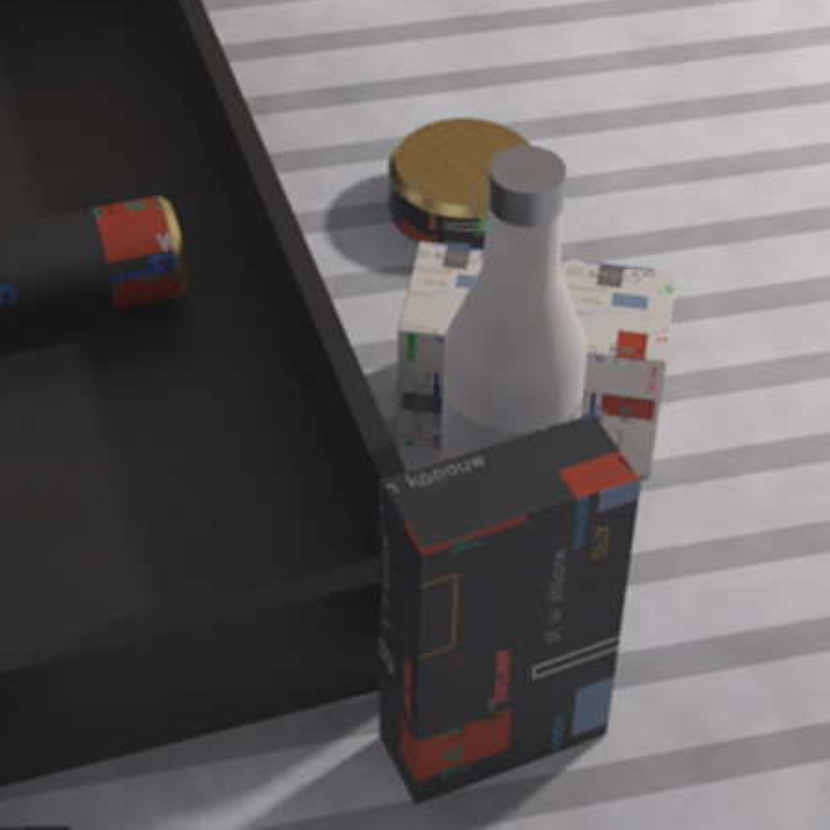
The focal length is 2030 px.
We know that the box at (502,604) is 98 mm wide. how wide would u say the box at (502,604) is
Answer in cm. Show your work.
True span ≈ 9.8 cm (as stated)
No estimate is needed, so the answer is 9.8 cm.
